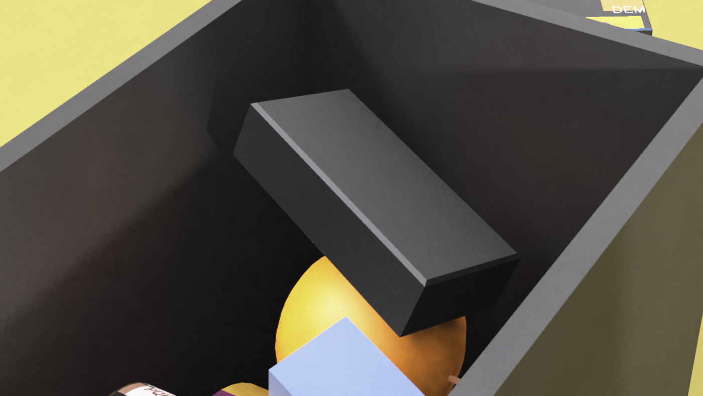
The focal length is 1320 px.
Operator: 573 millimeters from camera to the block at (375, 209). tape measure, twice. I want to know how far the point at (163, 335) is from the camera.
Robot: 688 millimeters
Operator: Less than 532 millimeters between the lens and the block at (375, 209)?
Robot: no
